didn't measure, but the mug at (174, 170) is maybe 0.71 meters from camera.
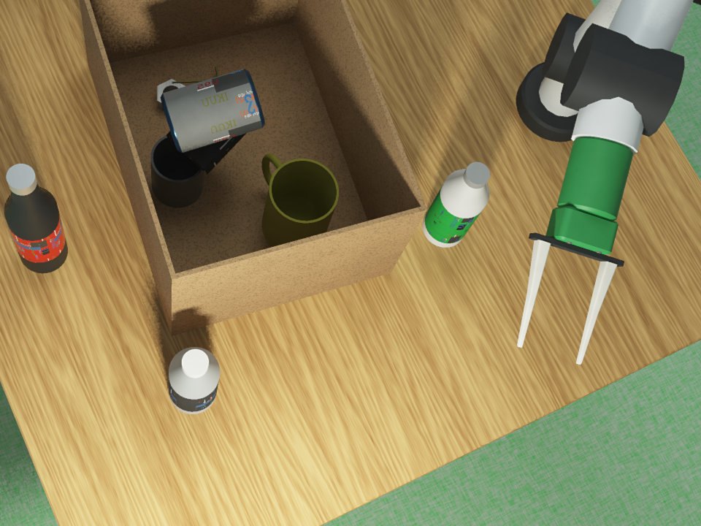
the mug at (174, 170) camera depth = 1.44 meters
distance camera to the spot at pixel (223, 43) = 1.52 meters
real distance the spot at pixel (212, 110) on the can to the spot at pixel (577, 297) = 0.56 meters
